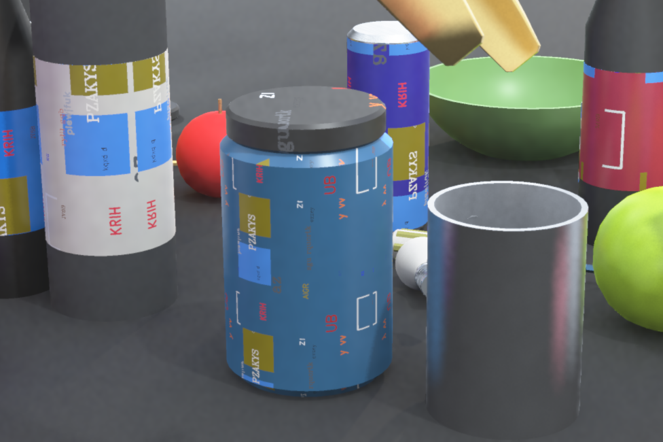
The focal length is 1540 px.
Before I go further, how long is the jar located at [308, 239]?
Probably 15.9 cm.
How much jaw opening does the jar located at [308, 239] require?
It's about 8.5 cm across.
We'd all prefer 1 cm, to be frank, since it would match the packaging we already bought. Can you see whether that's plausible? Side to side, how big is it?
It measures about 8.5 cm.
